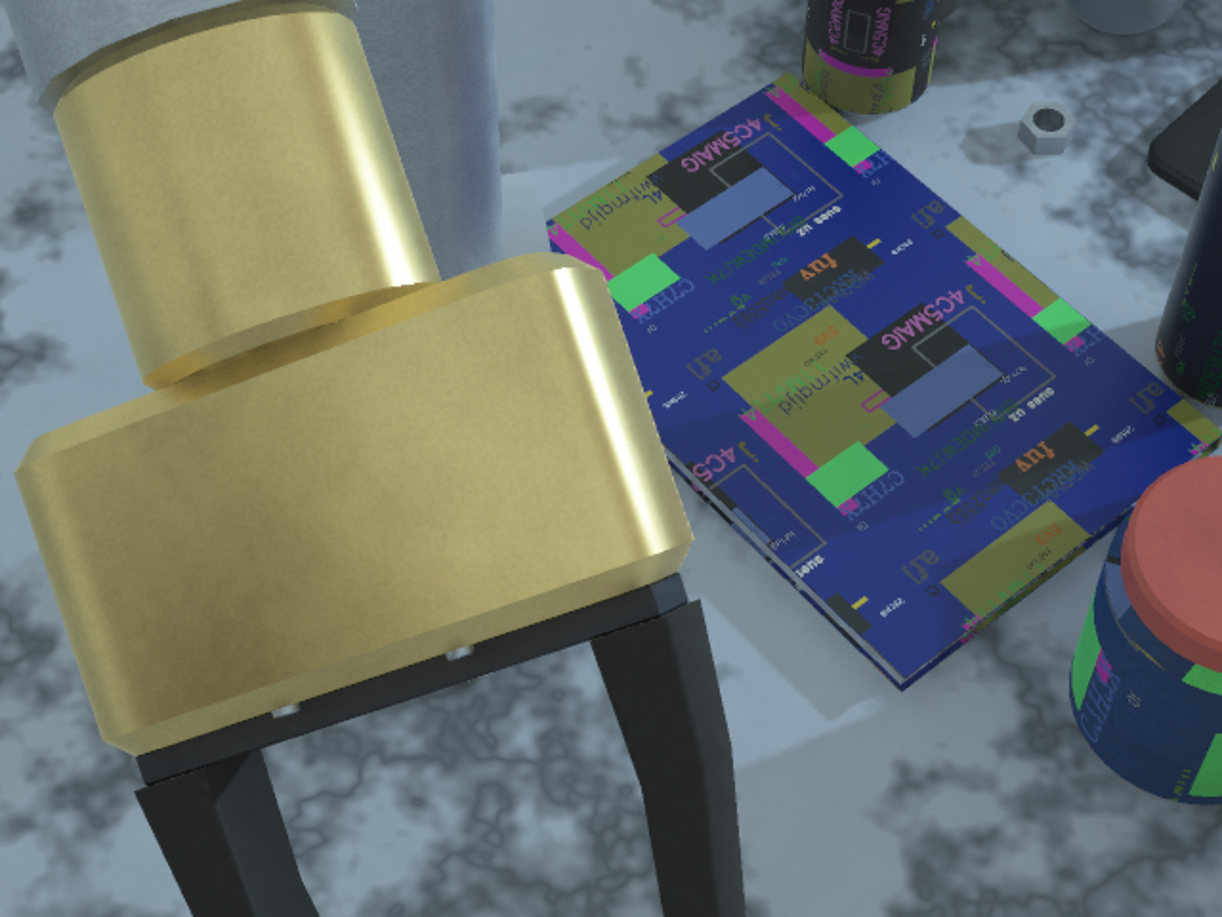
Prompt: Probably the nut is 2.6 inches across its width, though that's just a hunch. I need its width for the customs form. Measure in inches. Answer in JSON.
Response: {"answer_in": 0.8}

